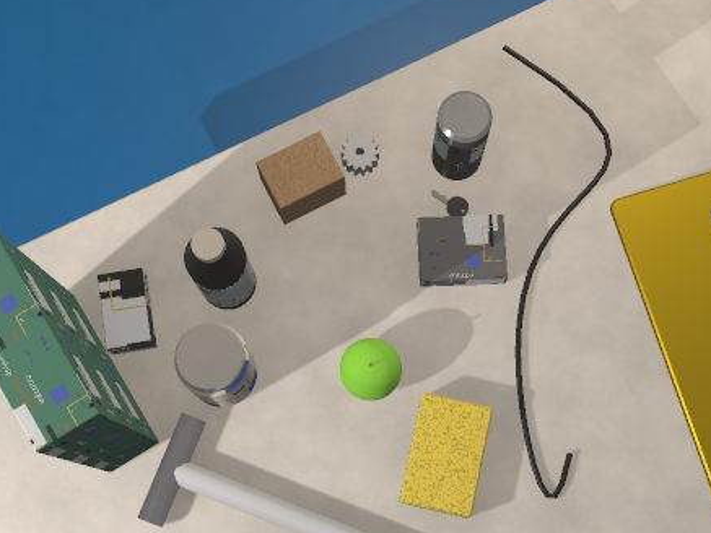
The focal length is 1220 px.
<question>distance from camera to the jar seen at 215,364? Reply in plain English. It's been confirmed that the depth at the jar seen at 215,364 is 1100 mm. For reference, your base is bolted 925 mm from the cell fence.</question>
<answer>It's 1100 mm, as stated.</answer>
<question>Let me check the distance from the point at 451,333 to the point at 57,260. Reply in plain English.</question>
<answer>I get 404 mm.</answer>
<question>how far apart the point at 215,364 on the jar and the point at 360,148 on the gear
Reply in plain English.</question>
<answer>Straight line: 284 mm.</answer>
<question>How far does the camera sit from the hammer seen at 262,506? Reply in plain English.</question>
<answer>That's 1158 mm.</answer>
